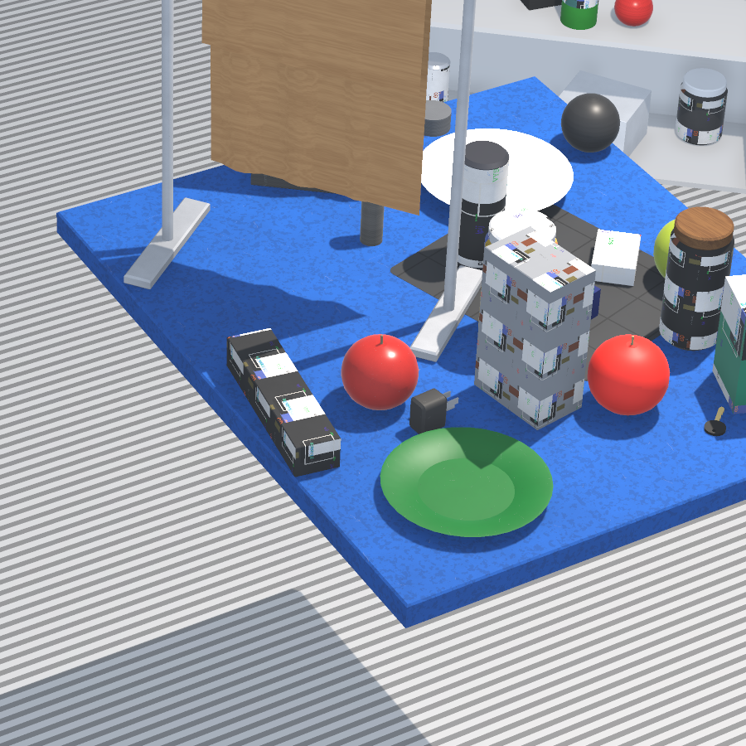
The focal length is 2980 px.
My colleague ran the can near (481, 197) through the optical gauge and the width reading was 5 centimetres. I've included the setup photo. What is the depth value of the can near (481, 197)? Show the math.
Physical span = 5.0 cm (your figure)
Edge pixels: (461, 203), (505, 206)
Span in pixels = sqrt((505 - 461)^2 + (206 - 203)^2) = 44 px
Distance from the camera = focal length * physical span / span in pixels = 2980 * 5.0 / 44 = 338.6 cm
